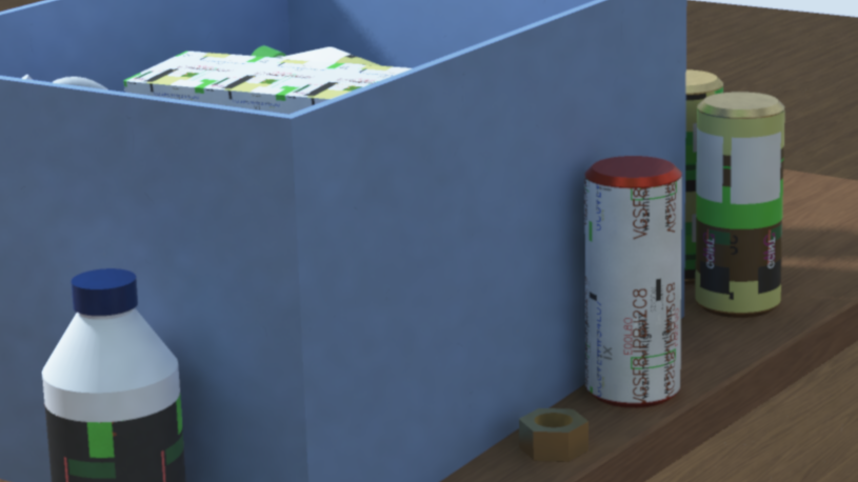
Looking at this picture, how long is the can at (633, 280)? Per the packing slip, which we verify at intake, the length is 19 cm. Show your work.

True span ≈ 19.0 cm (your figure)
No estimate is needed, so the answer is 19.0 cm.
